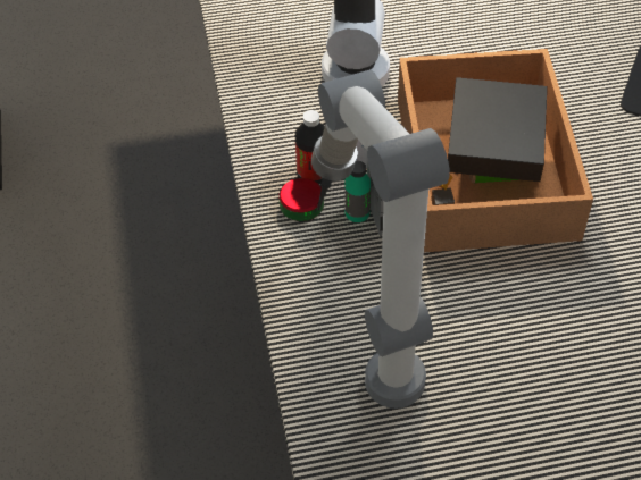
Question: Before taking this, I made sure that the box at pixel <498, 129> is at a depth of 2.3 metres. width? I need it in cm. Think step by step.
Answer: Depth: about 230.0 cm (given)
Edges: (452, 124), (544, 134)
Size in the image = sqrt((544 - 452)^2 + (134 - 124)^2) = 93 px
Focal length: about 1100 px
True size = depth * size in the image / focal length = 230.0 * 93 / 1100 = 19.4 cm
